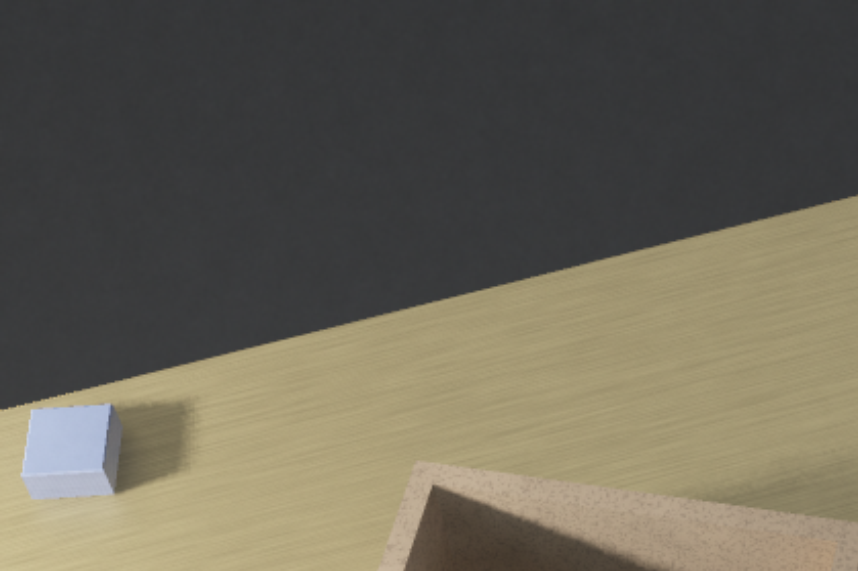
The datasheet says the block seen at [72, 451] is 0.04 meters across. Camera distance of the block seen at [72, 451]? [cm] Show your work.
Actual size: about 4.0 cm (from the question)
Endpoints: (26, 454), (120, 448)
Size in pixels = sqrt((120 - 26)^2 + (454 - 448)^2) = 94 px
Focal length: about 2610 px
Depth = focal length * actual size / size in pixels = 2610 * 4.0 / 94 = 111.1 cm
